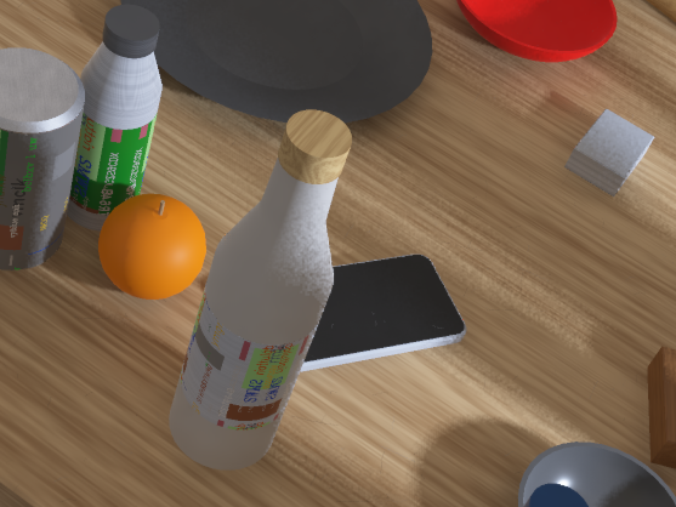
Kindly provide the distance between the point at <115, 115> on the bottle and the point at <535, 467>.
about 30.8 cm

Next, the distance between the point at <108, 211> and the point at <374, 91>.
about 23.5 cm

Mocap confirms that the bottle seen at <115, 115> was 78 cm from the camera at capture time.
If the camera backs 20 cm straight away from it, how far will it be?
98 cm

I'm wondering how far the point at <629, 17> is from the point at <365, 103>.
about 29.5 cm

